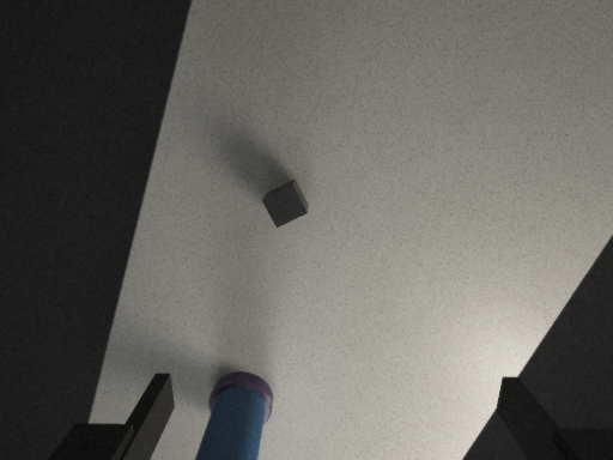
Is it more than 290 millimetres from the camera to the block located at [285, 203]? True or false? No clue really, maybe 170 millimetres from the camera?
true
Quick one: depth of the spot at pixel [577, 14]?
I'd say 370 millimetres.
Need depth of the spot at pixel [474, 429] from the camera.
531 millimetres from the camera.
